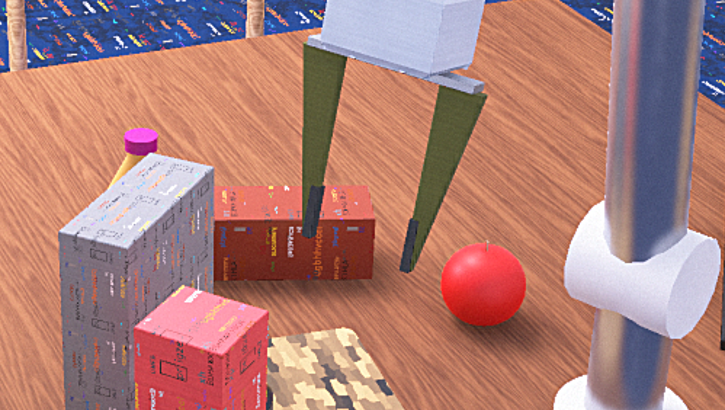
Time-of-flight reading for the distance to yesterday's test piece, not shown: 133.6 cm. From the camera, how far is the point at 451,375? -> ~161.2 cm
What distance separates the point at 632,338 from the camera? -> ~144.7 cm
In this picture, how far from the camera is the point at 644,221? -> ~138.7 cm
